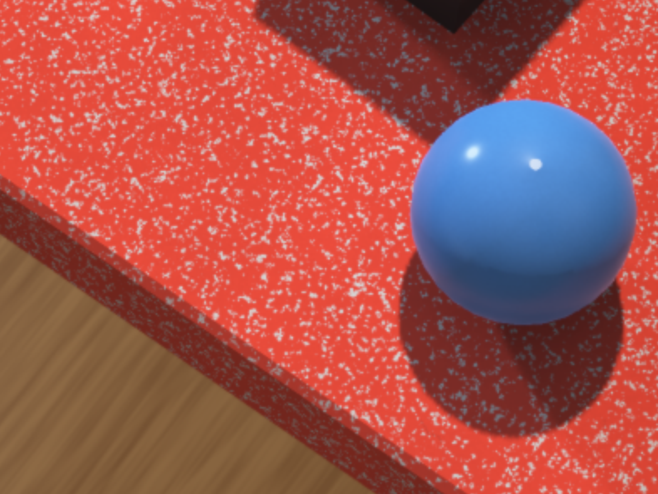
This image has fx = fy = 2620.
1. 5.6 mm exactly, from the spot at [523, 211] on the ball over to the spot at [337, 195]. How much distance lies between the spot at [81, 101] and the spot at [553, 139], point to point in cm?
10.3 centimetres
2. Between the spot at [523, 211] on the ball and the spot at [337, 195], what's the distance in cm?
Roughly 5.6 centimetres. The 5.6 mm figure must have the wrong number or unit.
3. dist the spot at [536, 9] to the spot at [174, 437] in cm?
95.7 centimetres
